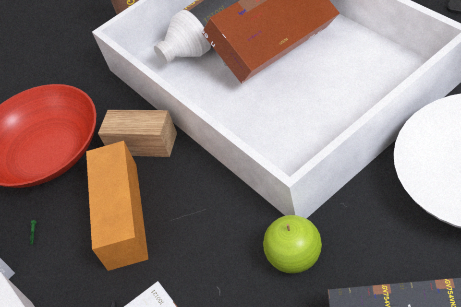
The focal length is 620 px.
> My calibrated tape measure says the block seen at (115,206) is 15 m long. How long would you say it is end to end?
15 m can't be right. It looks like about 15.1 centimeters.
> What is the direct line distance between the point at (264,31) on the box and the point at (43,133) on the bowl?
33.6 centimeters
